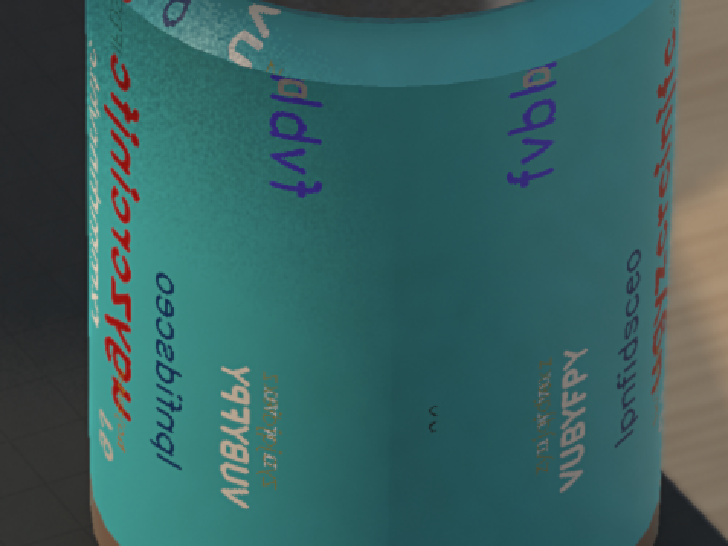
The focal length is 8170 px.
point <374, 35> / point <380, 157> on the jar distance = 0.5 in
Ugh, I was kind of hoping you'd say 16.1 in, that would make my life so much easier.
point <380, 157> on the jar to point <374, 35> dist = 0.5 in
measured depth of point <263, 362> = 35.2 in
